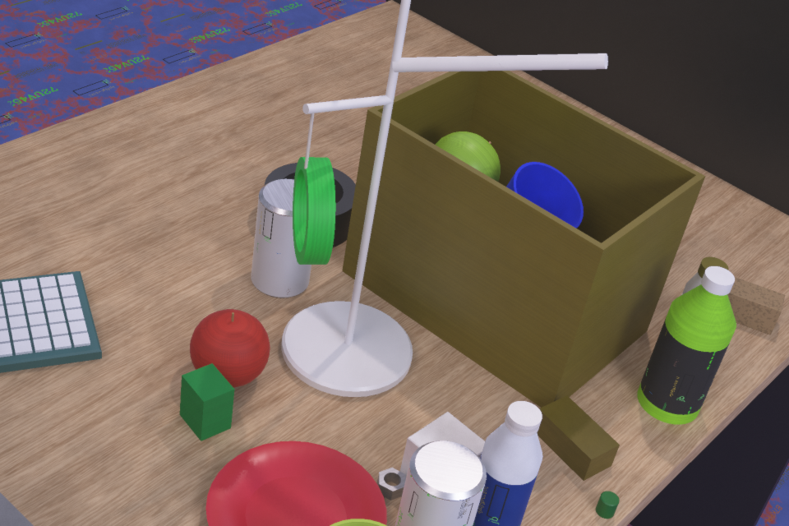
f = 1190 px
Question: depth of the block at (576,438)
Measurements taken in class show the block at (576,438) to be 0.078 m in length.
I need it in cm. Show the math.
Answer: Real size = 7.8 cm (from the question)
Edge pixels: (544, 406), (606, 468)
Size in pixels = √((606 − 544)² + (468 − 406)²) = 88 px
Distance from the camera = focal length × real size ÷ size in pixels = 1190 × 7.8 ÷ 88 = 105.5 cm
